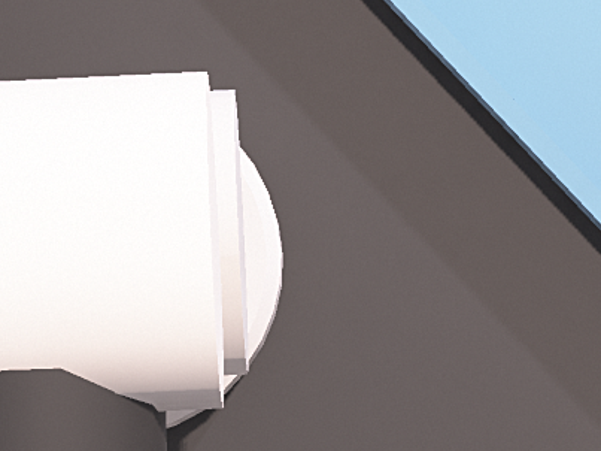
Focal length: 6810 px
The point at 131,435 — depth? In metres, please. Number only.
1.52
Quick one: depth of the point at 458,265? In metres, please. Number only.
1.95
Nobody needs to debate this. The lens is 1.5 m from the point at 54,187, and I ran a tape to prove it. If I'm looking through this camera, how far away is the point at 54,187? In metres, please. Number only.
1.5
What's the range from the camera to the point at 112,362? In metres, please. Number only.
1.51
